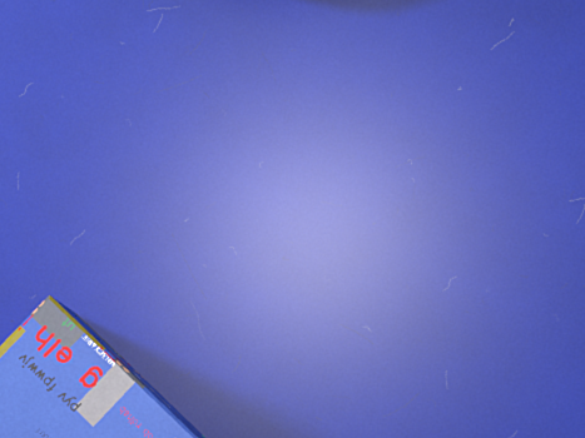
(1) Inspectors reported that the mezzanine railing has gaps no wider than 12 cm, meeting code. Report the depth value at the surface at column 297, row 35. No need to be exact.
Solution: That's 48 cm.
